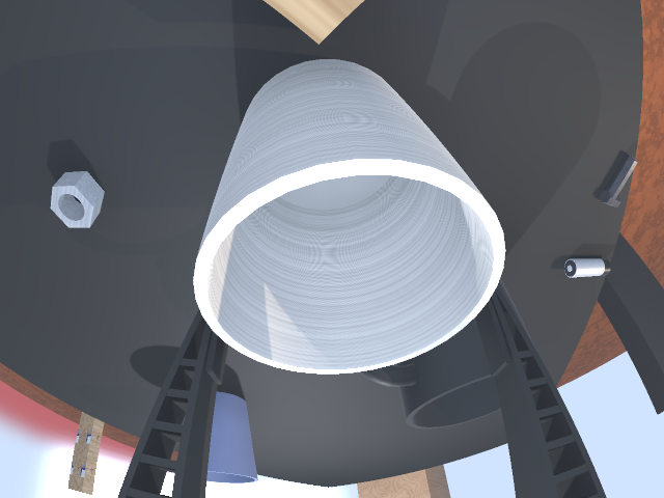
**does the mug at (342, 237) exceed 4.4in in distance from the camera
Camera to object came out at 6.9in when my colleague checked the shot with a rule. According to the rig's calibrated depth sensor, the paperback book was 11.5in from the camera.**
Yes

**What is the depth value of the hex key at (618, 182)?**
7.6in

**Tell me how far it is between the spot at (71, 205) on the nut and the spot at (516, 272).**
13.7in

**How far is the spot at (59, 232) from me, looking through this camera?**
7.4in

